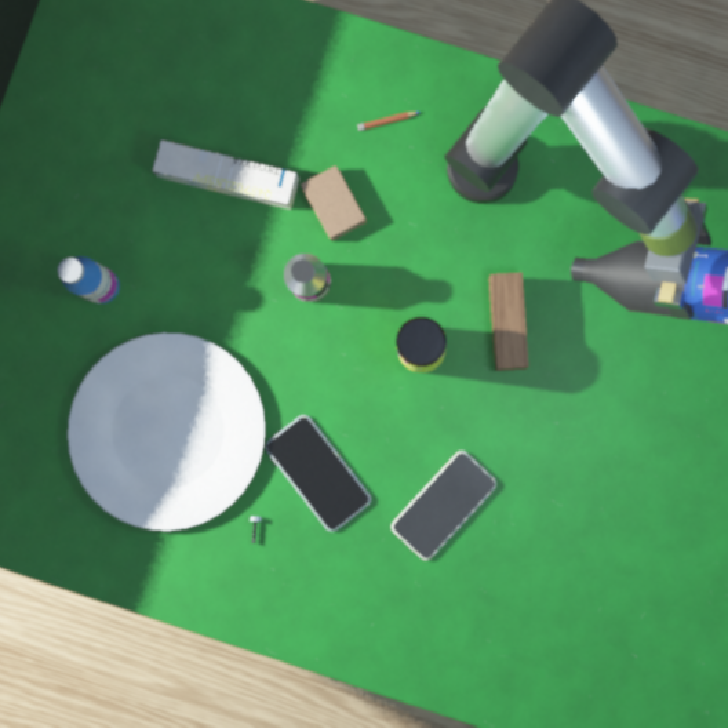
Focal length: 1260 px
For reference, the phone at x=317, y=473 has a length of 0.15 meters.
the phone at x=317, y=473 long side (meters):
0.15
